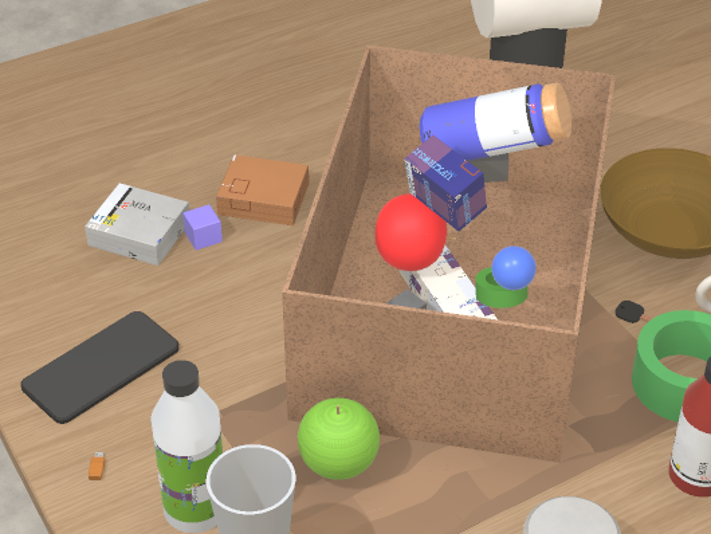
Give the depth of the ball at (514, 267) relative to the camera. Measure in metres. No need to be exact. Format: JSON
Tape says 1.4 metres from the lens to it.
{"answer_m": 1.4}

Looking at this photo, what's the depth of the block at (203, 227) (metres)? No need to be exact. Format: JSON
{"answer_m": 1.5}

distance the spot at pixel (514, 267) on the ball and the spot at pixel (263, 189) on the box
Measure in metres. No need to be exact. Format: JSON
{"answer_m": 0.3}

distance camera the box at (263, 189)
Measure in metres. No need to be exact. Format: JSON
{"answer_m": 1.6}

